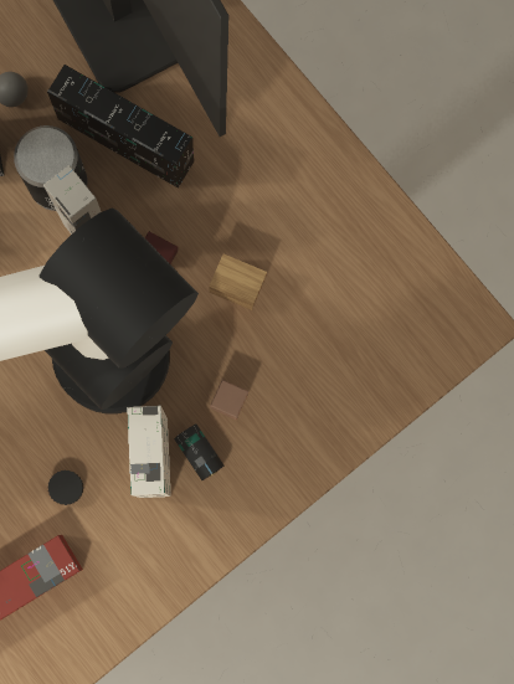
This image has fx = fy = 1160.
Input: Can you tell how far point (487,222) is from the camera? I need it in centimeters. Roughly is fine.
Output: About 228 centimetres
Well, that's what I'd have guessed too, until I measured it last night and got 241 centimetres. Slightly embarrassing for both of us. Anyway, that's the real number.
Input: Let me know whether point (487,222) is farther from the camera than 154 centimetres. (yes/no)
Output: Yes
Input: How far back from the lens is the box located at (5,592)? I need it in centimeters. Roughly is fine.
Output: About 141 centimetres
